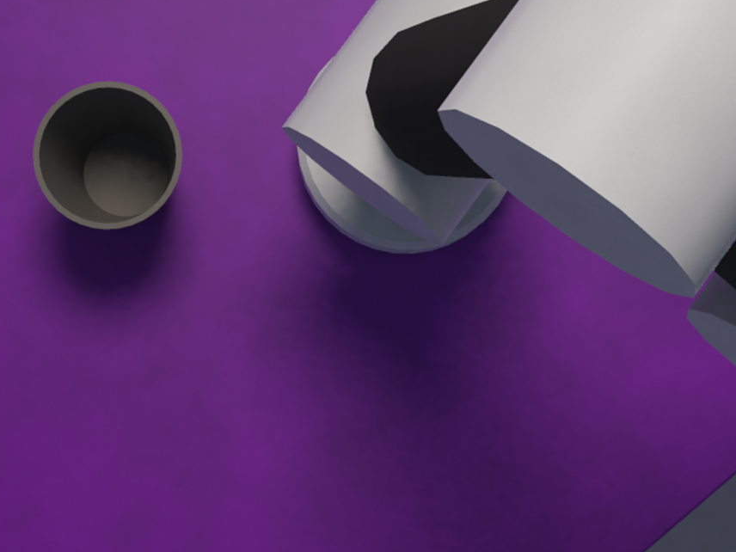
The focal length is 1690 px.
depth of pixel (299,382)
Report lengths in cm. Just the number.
93.9
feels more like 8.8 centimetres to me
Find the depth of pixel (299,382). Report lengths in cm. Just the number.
93.9
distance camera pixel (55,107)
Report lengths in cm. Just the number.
85.3
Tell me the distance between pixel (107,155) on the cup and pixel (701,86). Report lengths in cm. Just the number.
54
